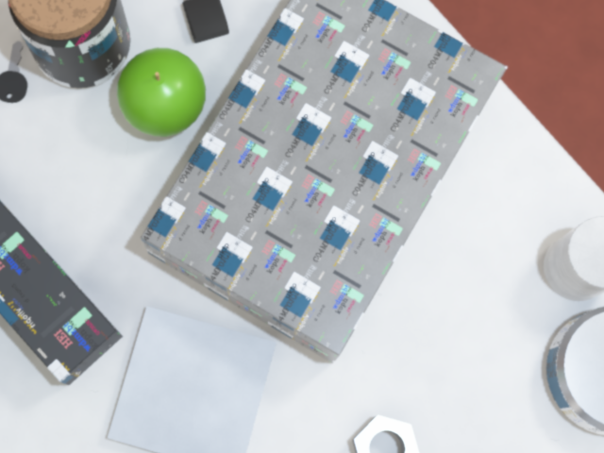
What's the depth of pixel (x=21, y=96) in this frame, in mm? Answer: 801 millimeters
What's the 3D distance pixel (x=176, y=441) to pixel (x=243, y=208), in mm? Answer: 164 millimeters
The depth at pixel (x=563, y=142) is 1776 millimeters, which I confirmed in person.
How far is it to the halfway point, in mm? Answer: 888 millimeters
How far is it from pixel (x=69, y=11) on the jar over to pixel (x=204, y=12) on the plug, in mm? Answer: 140 millimeters
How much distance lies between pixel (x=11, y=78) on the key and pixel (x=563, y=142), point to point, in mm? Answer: 1123 millimeters
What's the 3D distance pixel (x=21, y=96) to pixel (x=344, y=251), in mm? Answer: 278 millimeters
